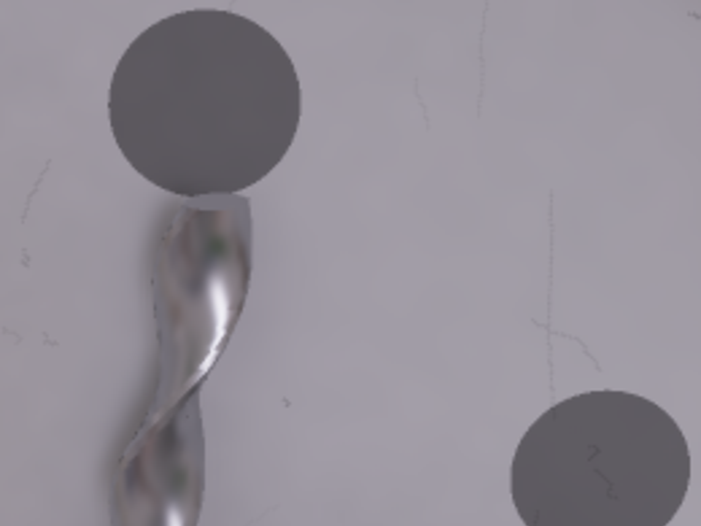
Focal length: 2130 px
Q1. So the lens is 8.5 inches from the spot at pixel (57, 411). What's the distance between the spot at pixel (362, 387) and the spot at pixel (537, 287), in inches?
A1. 0.8 inches

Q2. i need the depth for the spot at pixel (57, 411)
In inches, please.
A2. 8.5 inches

